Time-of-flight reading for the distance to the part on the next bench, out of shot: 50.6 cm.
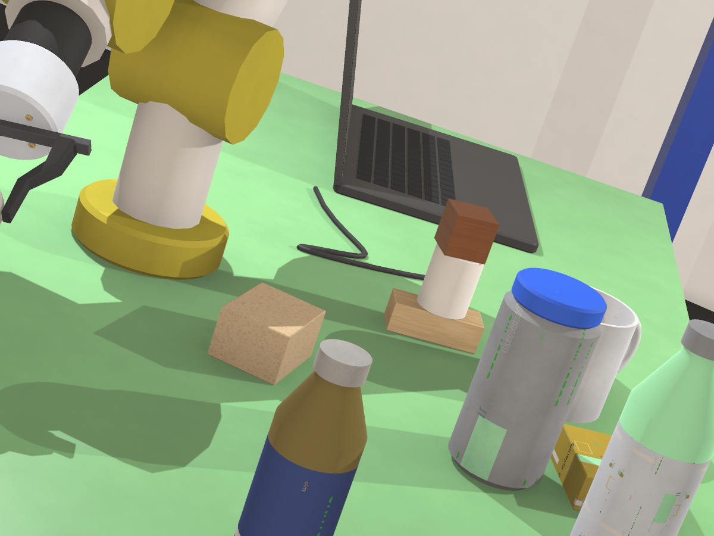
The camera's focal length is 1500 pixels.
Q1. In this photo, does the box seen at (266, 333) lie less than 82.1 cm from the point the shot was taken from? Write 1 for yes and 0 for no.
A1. 0

